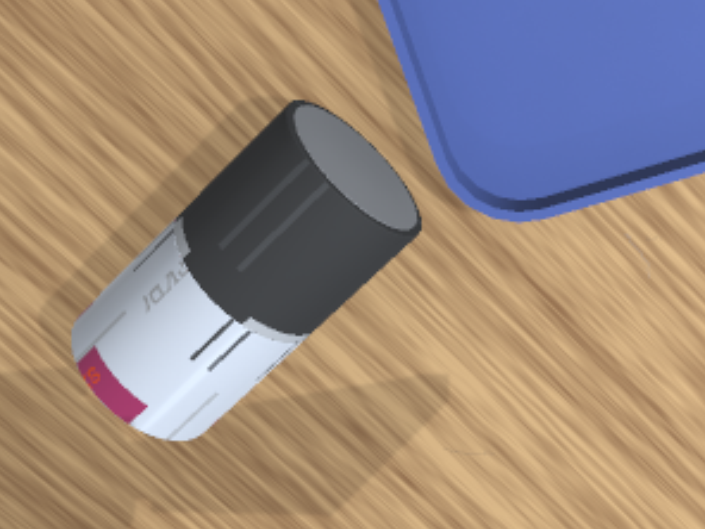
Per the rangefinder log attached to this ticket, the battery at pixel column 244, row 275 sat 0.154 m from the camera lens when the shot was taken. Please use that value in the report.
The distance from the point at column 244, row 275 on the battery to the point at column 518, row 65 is 0.051 m.
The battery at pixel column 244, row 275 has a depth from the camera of 0.154 m.
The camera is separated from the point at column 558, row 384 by 0.181 m.
